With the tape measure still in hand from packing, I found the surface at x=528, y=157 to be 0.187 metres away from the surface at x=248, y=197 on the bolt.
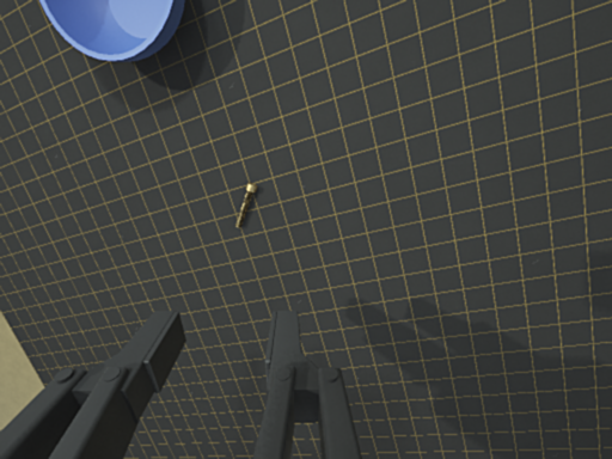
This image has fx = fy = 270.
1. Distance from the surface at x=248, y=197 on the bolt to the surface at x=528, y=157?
0.187 metres
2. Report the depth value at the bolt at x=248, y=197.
0.2 metres
